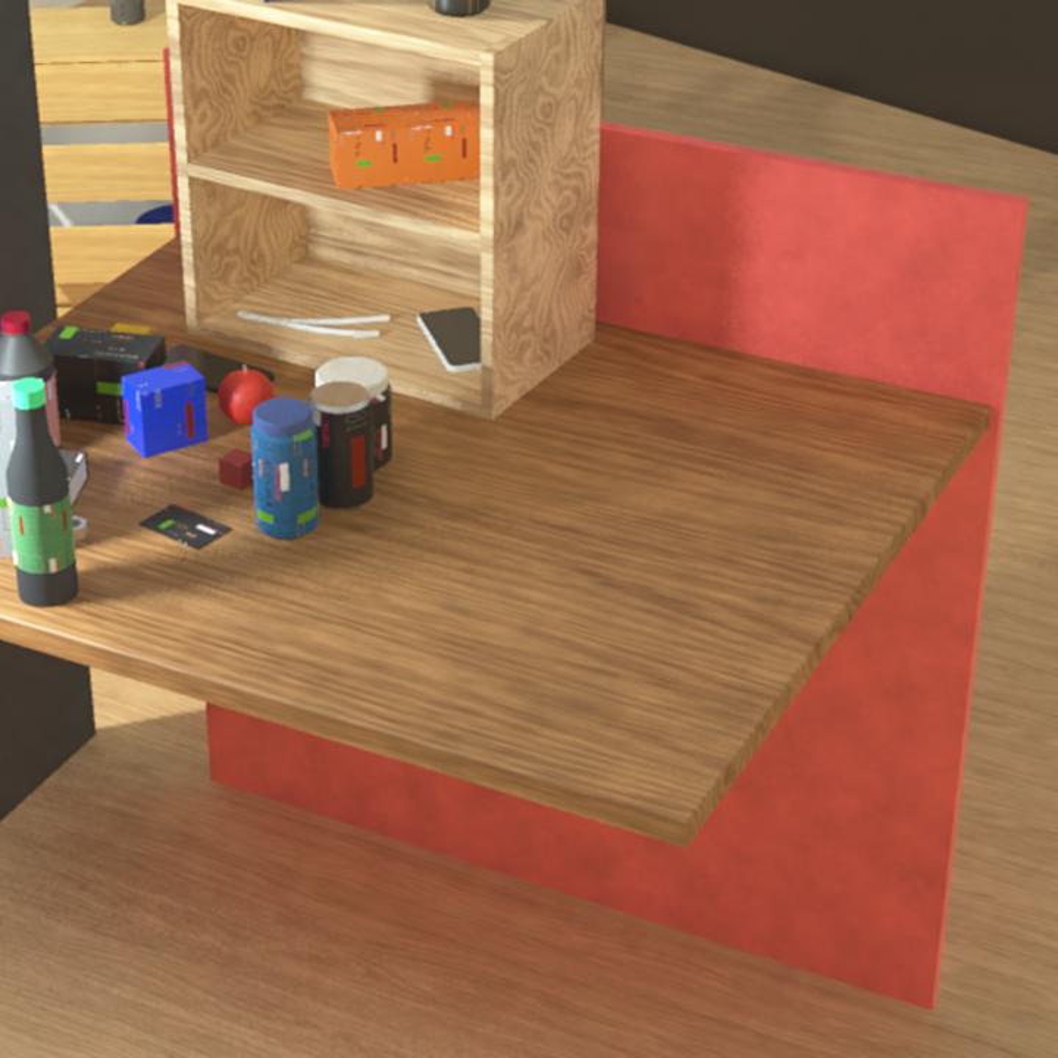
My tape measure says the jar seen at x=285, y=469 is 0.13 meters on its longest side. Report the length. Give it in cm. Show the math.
Actual size = 13.0 cm (as stated)
So the length is 13.0 cm.
